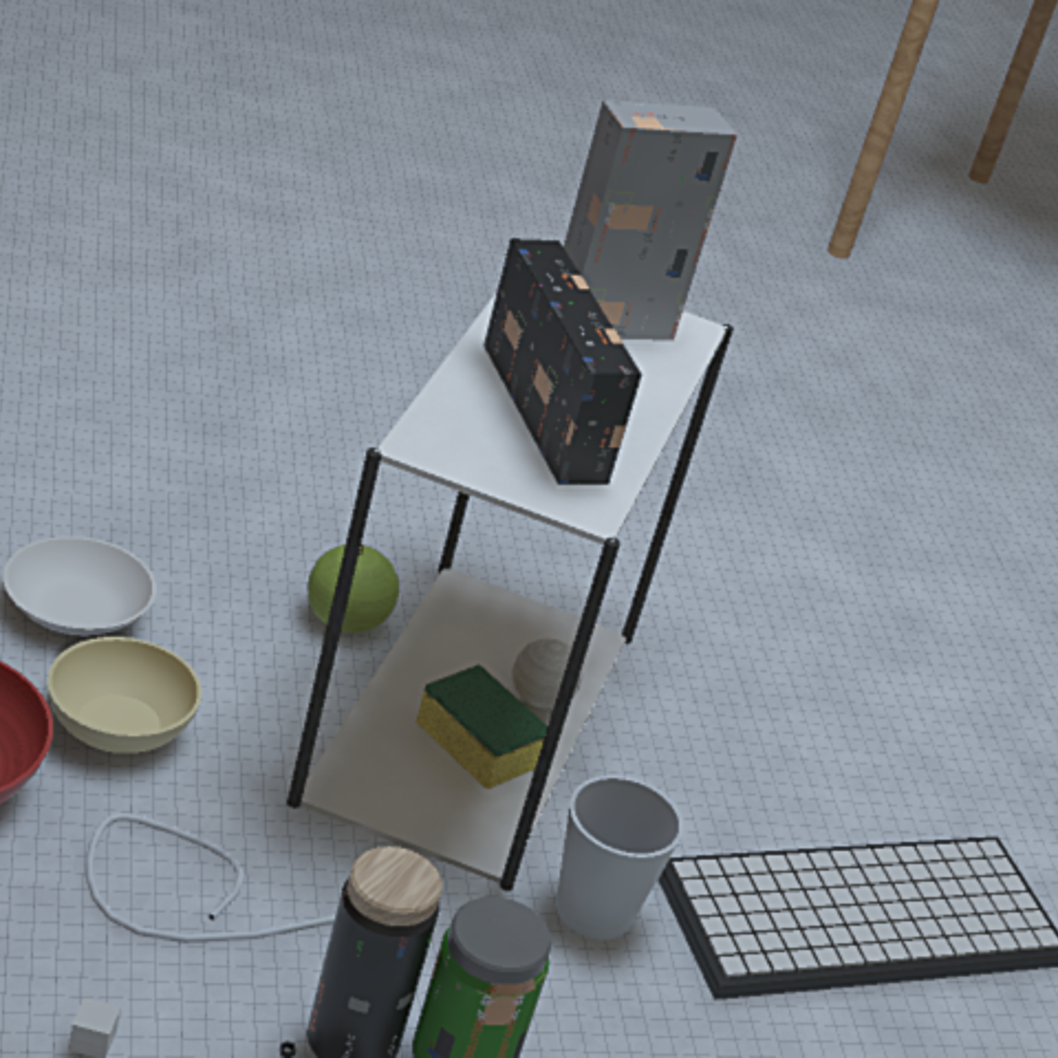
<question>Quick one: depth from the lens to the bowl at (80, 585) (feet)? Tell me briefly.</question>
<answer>Its depth is about 5.7 ft.</answer>
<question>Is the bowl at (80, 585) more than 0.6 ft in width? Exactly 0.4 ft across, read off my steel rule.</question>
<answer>No.</answer>
